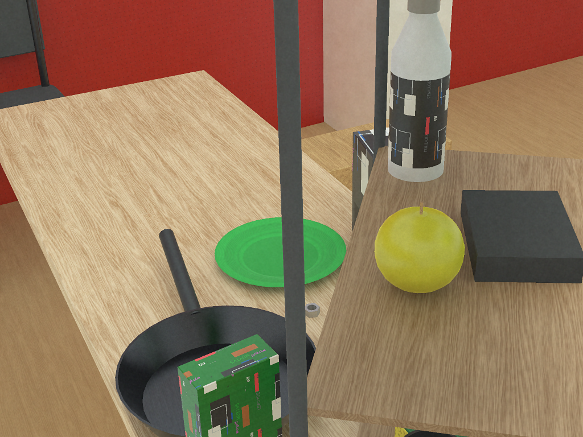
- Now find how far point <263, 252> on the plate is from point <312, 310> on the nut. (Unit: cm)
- approx 17.5cm
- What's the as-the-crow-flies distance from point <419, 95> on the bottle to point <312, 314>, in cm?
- About 44.2cm apart.
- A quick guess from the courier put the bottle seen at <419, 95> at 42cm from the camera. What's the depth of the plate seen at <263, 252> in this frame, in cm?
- Roughly 130.9cm.
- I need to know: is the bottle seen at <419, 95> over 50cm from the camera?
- yes
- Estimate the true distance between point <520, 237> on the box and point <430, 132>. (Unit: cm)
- That's roughly 16.4cm.
